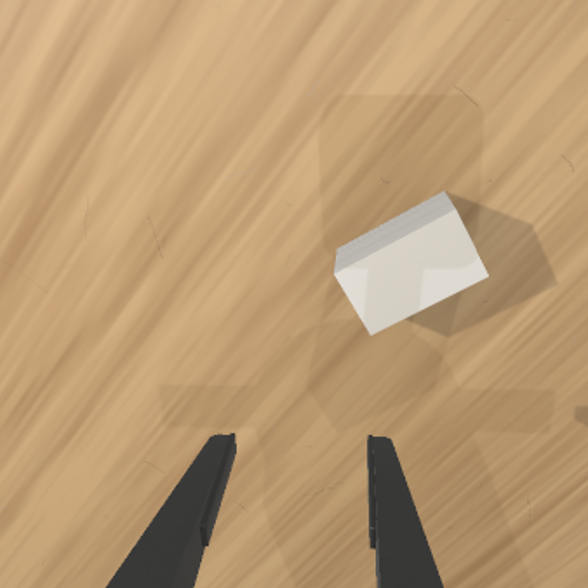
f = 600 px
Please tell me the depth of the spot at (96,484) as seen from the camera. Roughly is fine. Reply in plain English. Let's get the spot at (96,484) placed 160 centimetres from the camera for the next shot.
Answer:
24 centimetres from the camera.
